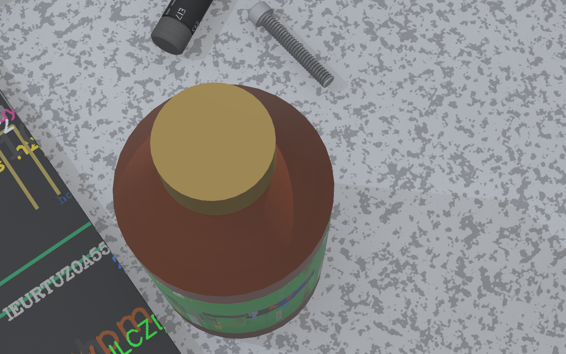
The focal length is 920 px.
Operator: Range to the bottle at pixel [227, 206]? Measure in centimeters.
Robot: 22.3 cm
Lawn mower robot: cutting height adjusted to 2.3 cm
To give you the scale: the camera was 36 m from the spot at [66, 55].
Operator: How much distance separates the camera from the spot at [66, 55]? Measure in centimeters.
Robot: About 36.4 cm, going by the photo. Is 36 m a typo?
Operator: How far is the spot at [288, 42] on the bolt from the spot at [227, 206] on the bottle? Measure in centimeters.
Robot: 14.8 cm
